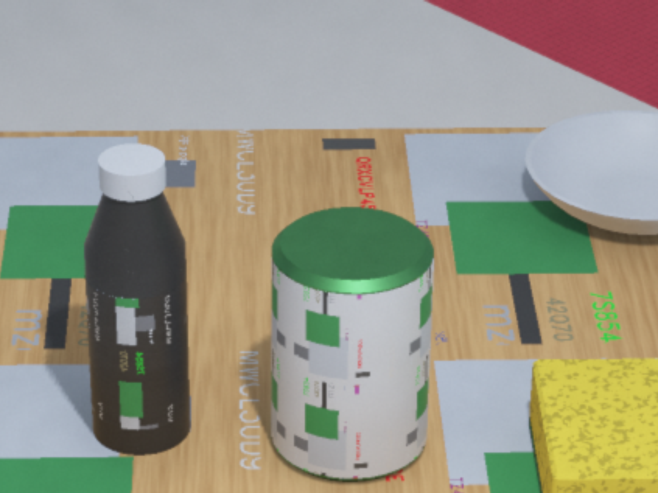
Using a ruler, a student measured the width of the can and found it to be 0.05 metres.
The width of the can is 0.05 metres.
